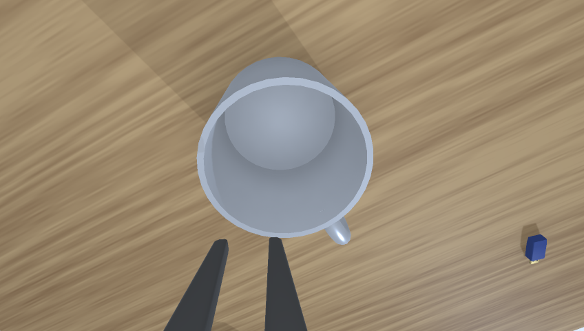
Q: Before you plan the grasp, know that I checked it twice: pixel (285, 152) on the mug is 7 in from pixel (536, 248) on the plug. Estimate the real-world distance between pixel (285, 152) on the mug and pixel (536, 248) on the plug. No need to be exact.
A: The answer is 7 in.
